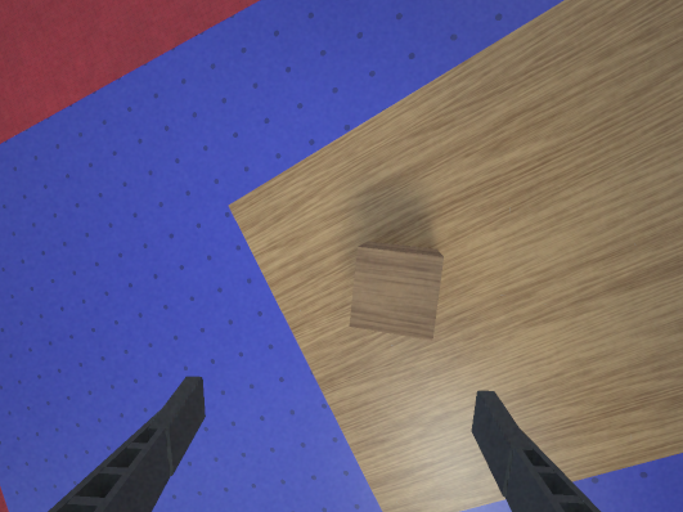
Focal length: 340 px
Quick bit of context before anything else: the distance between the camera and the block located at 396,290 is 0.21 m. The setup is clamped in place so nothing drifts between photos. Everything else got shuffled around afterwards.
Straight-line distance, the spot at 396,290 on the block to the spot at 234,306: 0.152 m.
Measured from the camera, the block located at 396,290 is 0.21 m away.
